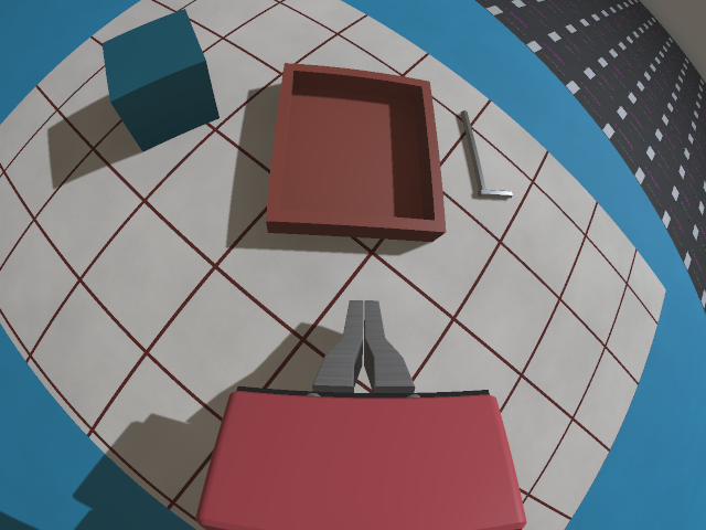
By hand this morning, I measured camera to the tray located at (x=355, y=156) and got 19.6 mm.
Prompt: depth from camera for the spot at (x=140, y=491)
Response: around 13.8 cm

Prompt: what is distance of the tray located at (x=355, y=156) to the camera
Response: That 19.6 mm doesn't fit this picture. I'd estimate 19.6 cm.

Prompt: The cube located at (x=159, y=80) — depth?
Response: around 13.5 cm

